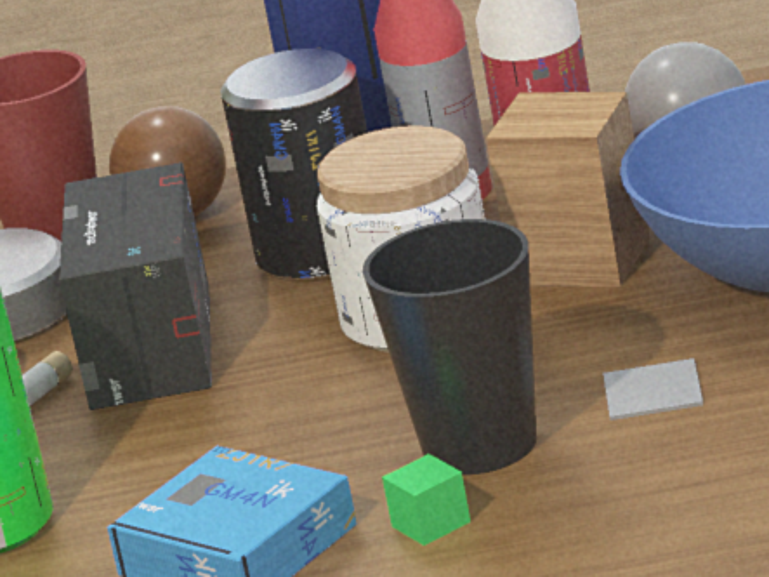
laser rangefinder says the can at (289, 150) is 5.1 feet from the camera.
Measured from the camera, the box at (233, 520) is 4.4 feet away.
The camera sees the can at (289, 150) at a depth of 5.1 feet.
